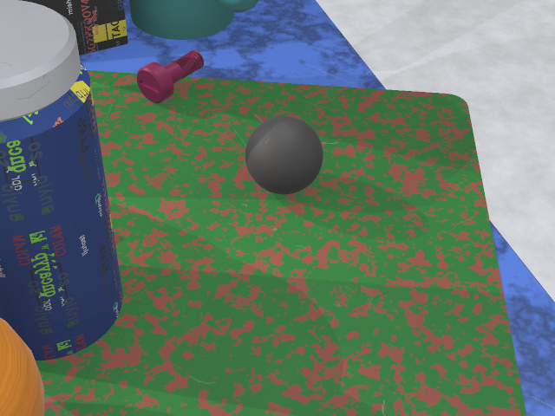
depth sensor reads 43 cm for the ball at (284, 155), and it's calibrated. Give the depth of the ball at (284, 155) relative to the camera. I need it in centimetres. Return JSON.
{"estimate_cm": 43}

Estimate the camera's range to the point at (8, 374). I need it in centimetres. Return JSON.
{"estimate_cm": 28.5}

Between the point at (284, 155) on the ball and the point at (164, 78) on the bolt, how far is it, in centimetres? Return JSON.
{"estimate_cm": 12.4}

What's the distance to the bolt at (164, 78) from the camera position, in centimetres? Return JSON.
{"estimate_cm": 51}

